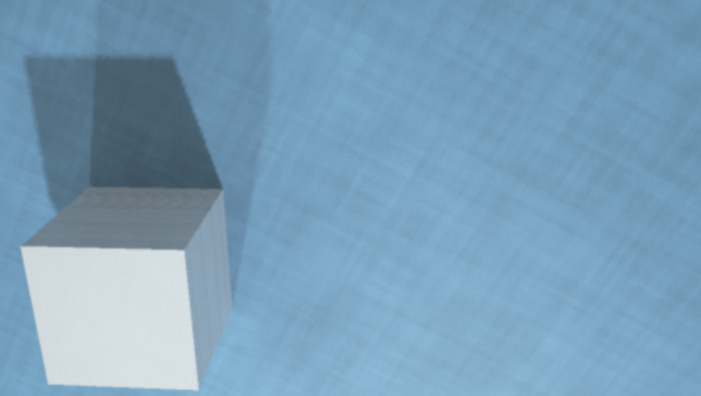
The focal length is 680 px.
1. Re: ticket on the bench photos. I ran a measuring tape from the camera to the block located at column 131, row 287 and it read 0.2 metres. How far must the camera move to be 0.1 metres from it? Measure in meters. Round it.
0.1 metres.
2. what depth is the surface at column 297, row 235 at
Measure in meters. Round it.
Approx. 0.24 metres.
